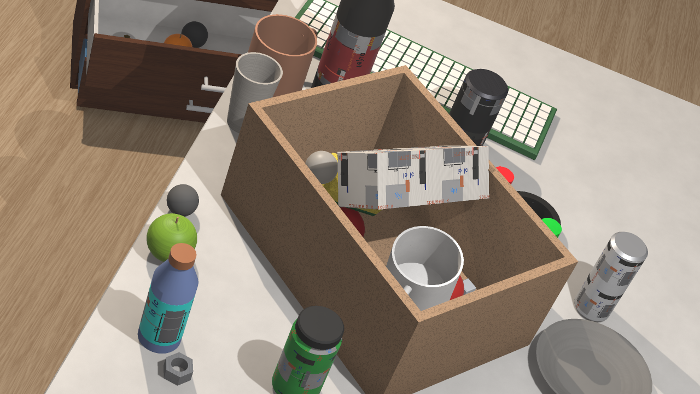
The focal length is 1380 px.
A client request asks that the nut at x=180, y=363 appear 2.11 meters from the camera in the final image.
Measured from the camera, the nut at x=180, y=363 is 1.65 meters away.
